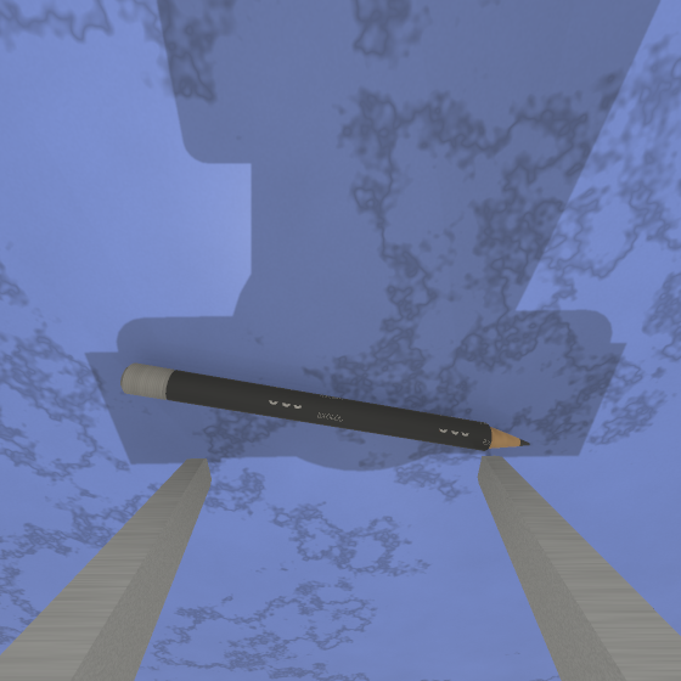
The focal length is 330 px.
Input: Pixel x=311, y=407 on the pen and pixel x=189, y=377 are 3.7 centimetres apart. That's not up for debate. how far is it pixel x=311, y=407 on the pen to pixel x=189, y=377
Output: 3.7 centimetres
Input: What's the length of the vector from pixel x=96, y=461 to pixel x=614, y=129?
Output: 18.1 centimetres
